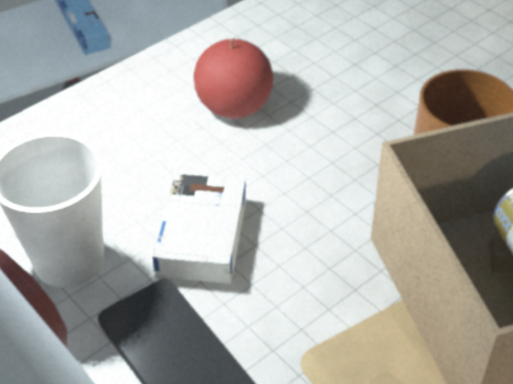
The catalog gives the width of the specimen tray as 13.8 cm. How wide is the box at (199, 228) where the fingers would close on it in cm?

7.1 cm

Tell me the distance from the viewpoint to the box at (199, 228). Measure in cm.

79.4 cm

